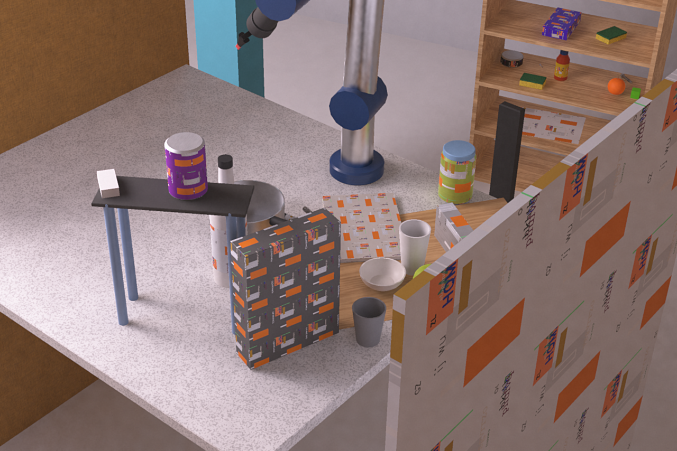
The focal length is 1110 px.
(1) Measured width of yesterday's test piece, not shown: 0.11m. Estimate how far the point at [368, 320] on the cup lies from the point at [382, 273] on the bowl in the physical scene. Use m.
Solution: 0.25m
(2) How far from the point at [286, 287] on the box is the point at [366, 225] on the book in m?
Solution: 0.48m
